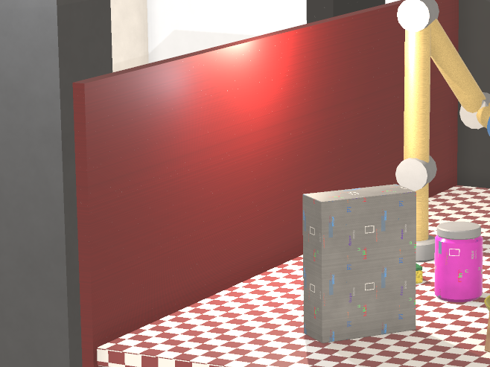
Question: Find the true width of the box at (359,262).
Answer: It measures about 0.17 m.

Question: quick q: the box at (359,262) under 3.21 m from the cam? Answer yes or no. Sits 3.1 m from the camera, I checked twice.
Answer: Yes.

